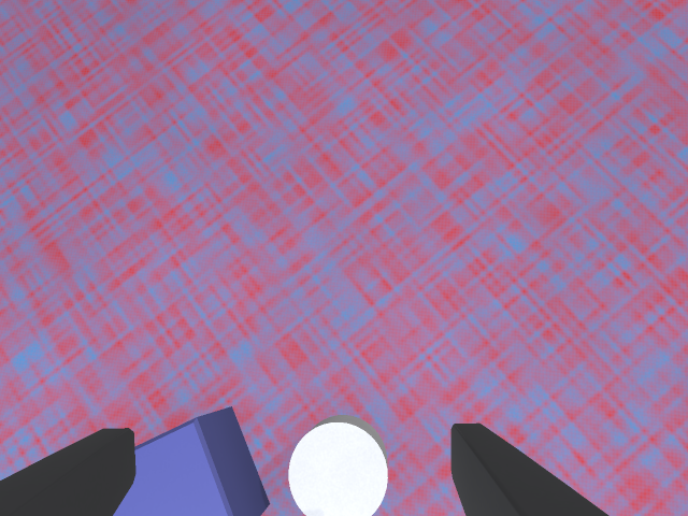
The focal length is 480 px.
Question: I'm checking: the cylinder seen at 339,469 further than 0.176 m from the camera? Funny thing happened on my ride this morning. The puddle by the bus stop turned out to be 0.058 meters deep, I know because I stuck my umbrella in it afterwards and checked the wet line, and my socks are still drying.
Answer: No

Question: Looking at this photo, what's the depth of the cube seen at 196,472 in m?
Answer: 0.136 m

